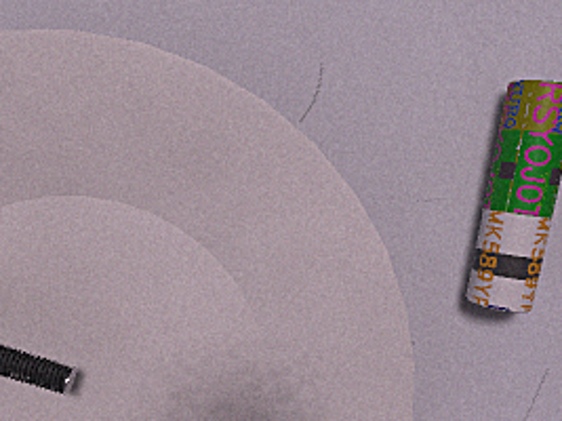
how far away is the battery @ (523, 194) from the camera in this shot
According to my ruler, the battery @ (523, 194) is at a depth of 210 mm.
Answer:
210 mm
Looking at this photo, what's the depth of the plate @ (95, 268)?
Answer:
approximately 226 mm
